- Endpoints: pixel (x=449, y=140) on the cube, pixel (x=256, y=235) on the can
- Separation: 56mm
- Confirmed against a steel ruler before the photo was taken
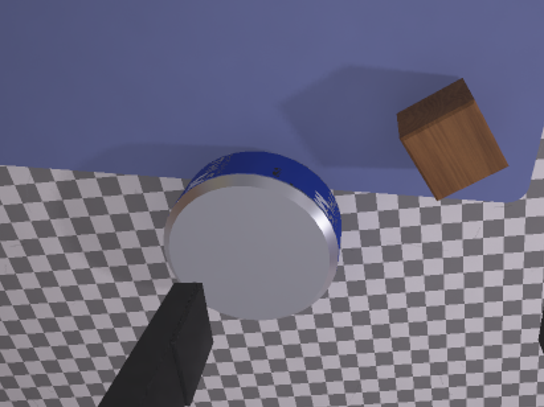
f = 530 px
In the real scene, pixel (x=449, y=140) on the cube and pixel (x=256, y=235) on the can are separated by 56mm, point to point.
